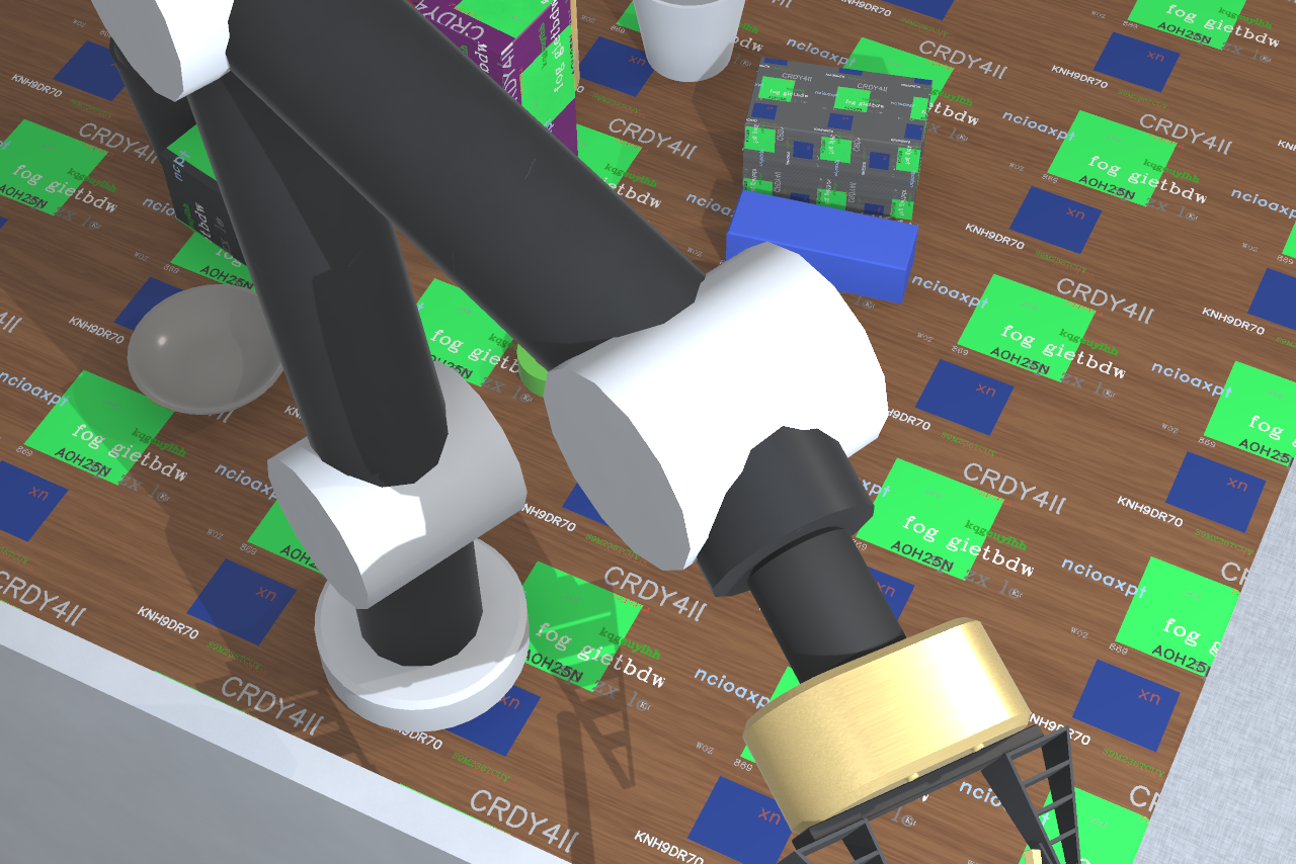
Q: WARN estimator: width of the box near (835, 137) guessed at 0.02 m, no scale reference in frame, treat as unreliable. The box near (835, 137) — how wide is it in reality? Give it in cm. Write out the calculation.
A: Depth ≈ 150.0 cm
Opposite edges: (744, 124), (922, 150)
Span in the image = √((922 − 744)² + (150 − 124)²) = 180 px
Focal length ≈ 2220 px
Physical span = depth × span in the image / focal length = 150.0 × 180 / 2220 = 12.2 cm
